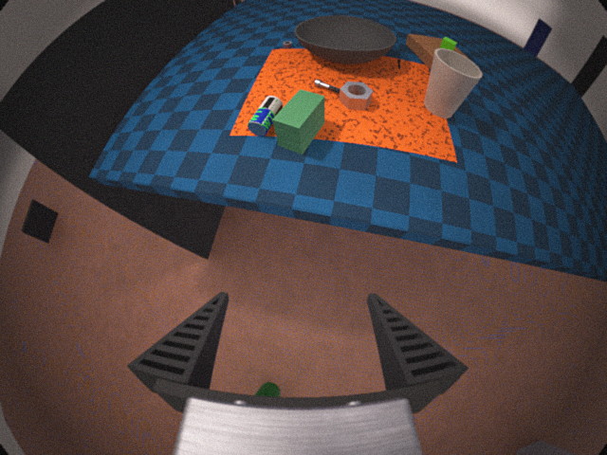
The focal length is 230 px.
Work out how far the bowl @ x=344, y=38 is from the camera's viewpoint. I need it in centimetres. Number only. 33.5
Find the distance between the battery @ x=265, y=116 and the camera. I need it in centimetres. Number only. 24.8
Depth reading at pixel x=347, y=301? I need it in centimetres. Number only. 92.9
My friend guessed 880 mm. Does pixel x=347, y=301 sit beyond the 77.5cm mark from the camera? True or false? True.
